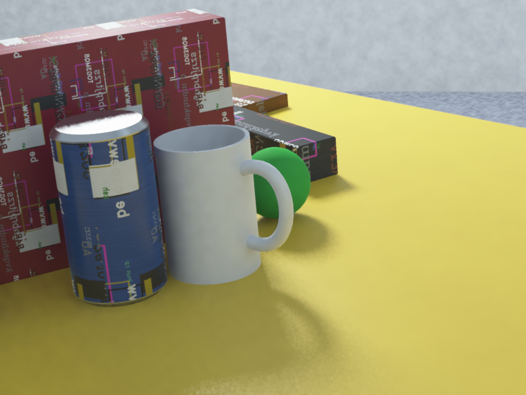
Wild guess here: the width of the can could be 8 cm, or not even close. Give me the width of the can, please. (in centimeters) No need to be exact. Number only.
6
